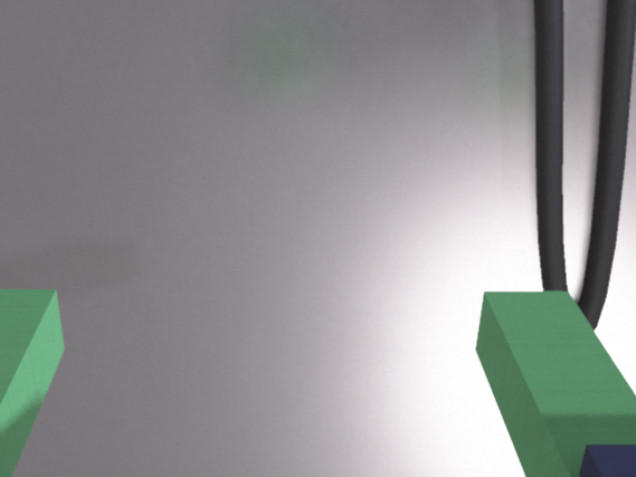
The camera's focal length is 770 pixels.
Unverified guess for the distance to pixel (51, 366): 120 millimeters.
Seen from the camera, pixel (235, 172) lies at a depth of 183 millimeters.
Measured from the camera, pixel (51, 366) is 112 millimeters away.
